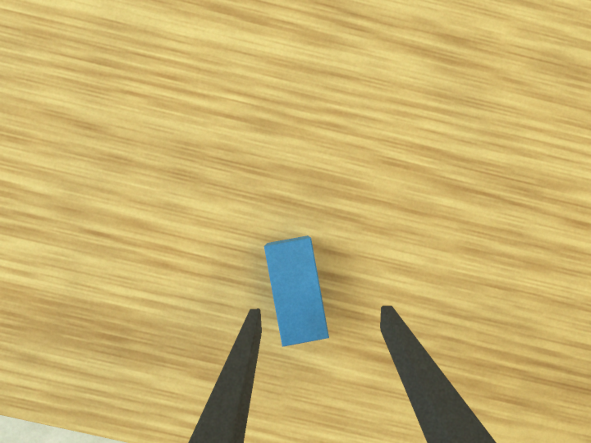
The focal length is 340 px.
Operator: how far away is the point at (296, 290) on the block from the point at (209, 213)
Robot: About 0.087 m, straight-line.
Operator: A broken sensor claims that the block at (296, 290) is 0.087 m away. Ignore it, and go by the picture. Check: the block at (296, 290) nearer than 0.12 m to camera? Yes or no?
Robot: no
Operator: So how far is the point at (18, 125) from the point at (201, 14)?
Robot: I'd say 0.153 m.
